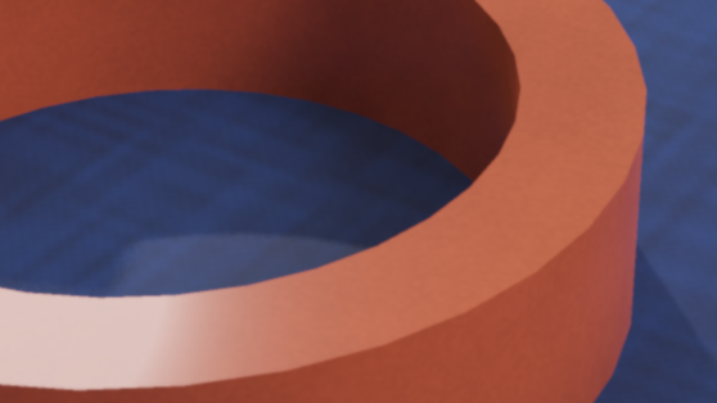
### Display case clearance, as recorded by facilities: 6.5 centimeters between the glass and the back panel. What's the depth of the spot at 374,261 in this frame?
About 21.1 centimeters.

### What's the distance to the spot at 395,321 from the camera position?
The camera is 20.3 centimeters from the spot at 395,321.

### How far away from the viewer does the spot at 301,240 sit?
The spot at 301,240 sits about 25.6 centimeters away.

